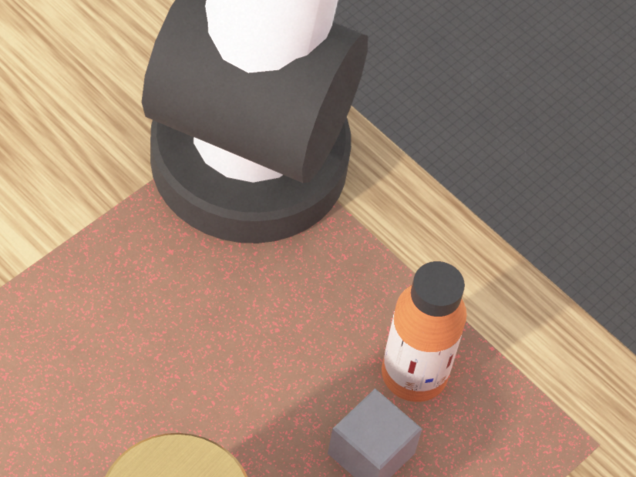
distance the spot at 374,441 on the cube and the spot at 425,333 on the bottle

Estimated: 72 mm.

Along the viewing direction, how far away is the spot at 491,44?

2292 mm or so.

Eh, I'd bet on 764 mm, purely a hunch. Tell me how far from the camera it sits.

It's about 2292 mm away.

